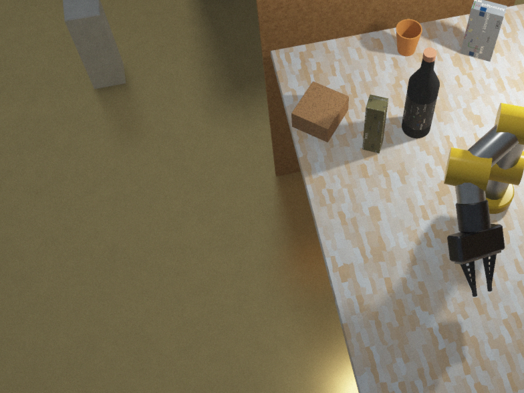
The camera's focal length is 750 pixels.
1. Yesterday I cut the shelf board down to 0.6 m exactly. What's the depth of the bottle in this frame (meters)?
Depth: 1.8 m.
